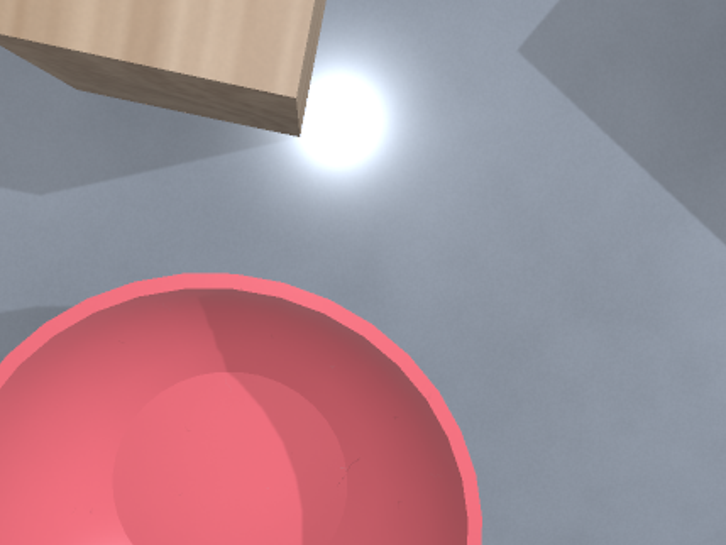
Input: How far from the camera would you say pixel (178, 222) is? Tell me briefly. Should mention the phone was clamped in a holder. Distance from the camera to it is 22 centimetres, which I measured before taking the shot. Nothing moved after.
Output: It's 22 centimetres, as stated.
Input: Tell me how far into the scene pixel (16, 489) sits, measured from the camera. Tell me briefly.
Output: It's 19.5 centimetres away.
